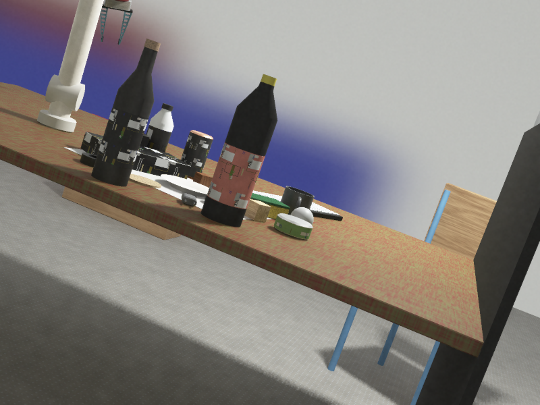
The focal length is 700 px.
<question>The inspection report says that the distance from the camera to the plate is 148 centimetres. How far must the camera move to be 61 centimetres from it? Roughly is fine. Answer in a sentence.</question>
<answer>It works out to 87 centimetres.</answer>
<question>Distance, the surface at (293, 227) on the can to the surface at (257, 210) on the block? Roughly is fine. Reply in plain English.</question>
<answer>Straight-line distance, the surface at (293, 227) on the can to the surface at (257, 210) on the block: 8 centimetres.</answer>
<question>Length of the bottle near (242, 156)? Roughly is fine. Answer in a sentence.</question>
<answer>The span of the bottle near (242, 156) along its longest direction is 27 centimetres.</answer>
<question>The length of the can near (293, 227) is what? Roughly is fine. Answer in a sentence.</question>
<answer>The span of the can near (293, 227) along its longest direction is 7 centimetres.</answer>
